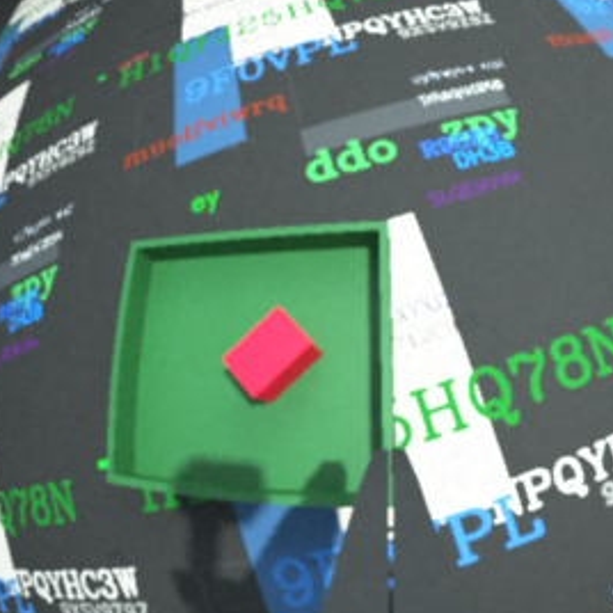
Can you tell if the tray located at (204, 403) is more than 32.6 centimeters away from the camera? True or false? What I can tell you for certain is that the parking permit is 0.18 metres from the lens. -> False.
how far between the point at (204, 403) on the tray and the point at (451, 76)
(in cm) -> 26.2 centimeters.
